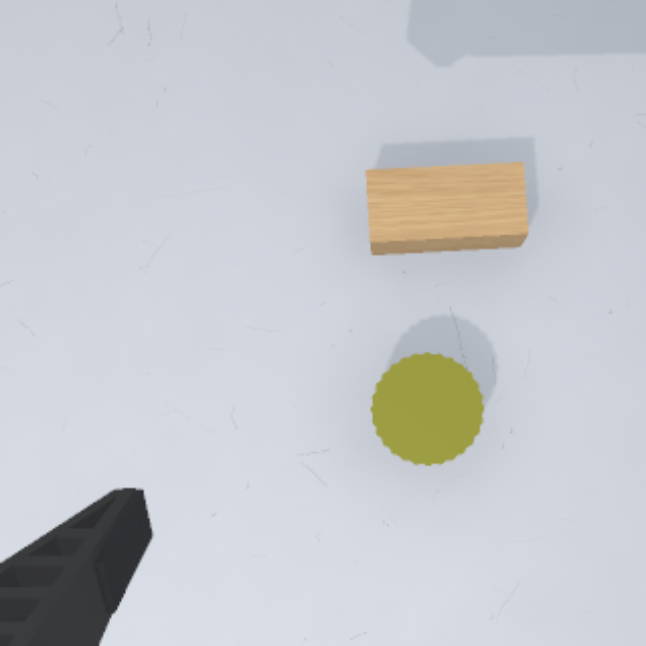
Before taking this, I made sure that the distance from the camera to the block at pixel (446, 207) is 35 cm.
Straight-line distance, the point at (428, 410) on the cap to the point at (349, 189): 12 cm.
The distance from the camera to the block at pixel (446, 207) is 35 cm.
